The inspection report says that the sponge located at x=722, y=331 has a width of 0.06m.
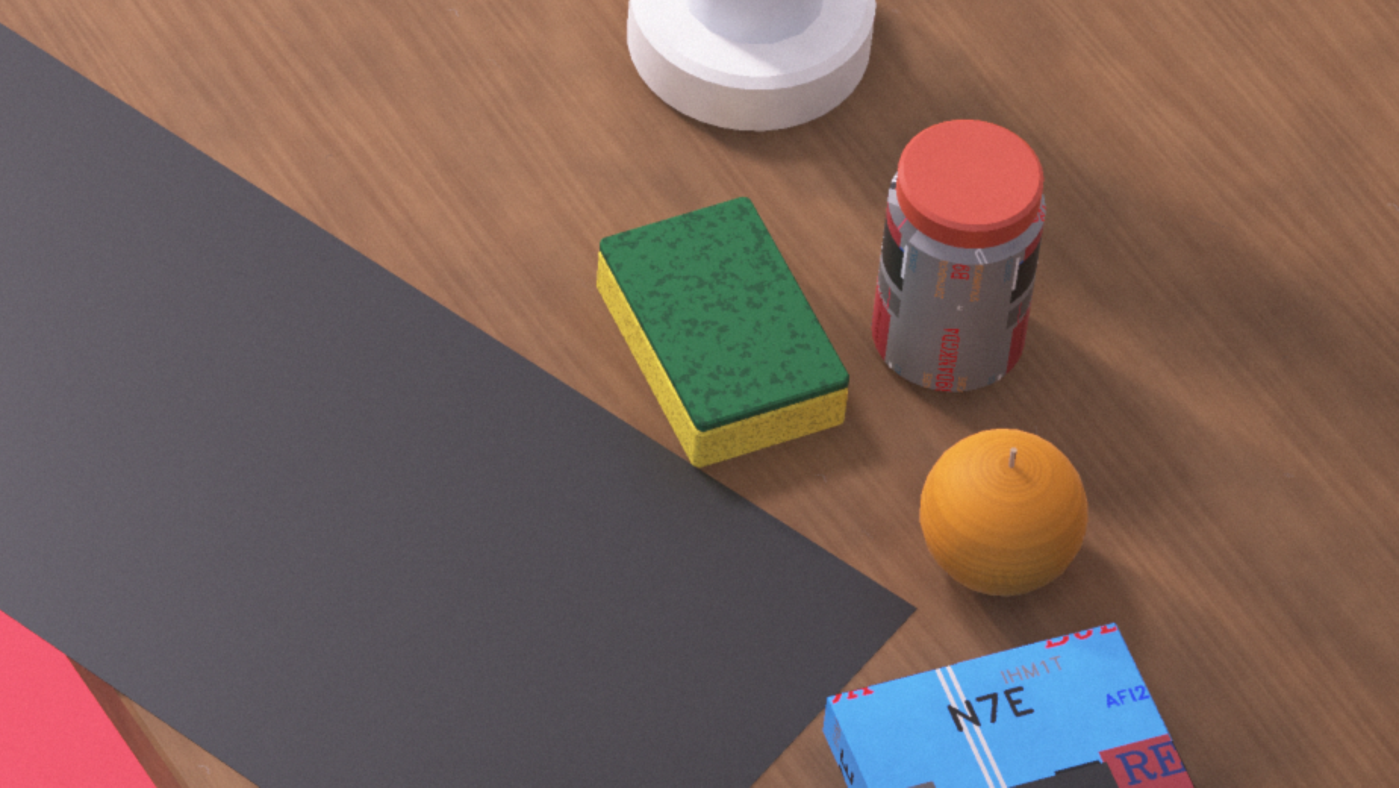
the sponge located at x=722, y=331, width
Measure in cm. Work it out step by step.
Actual span = 6.0 cm, as given
Answer: 6.0 cm
